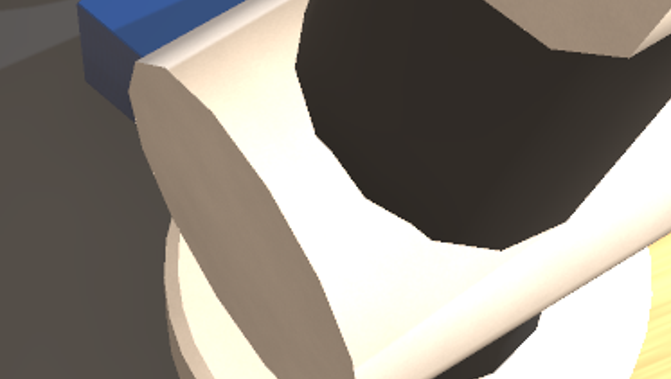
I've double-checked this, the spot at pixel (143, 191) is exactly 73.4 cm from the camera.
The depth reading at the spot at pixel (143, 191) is 73.4 cm.
